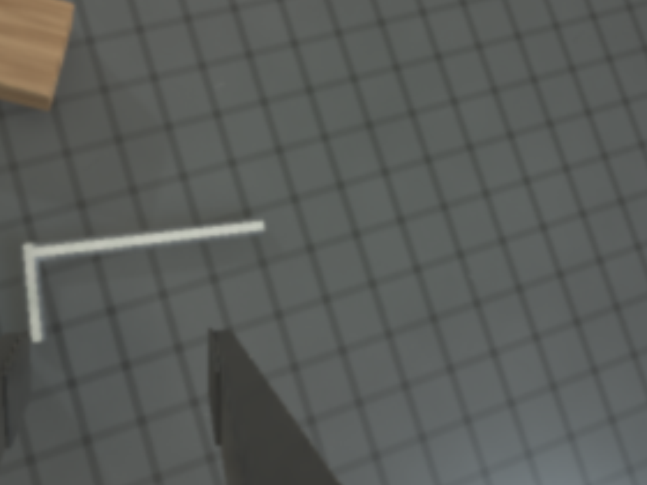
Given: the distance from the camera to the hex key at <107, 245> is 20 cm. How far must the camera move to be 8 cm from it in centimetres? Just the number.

12

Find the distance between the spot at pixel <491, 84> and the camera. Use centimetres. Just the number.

25.6

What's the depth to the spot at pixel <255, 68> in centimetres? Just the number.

22.5

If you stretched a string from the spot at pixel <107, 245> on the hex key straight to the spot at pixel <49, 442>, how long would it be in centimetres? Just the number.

5.7

